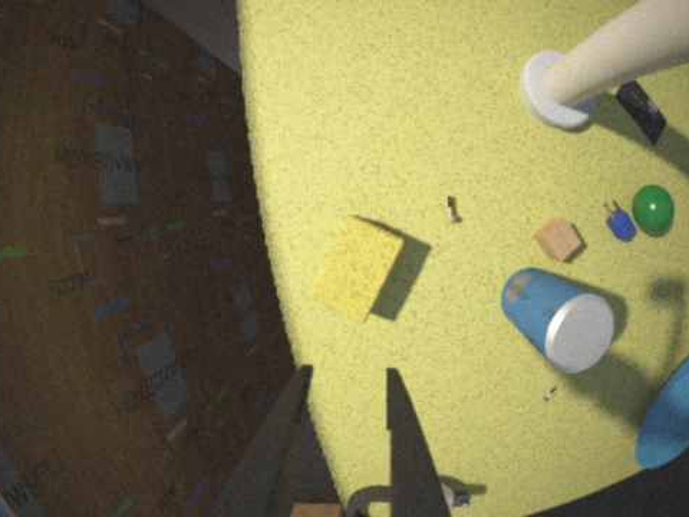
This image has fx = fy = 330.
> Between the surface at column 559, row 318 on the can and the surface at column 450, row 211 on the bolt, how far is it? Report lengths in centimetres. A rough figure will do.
It's about 15 centimeters.
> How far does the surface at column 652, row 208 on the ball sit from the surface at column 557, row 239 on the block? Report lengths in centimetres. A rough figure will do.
It comes to 13 centimeters.
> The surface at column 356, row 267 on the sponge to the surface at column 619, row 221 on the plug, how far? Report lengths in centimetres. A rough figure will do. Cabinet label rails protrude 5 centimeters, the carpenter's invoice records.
Looks like 29 centimeters.
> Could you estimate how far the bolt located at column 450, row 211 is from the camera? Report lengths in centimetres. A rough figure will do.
Its depth is about 30 centimeters.
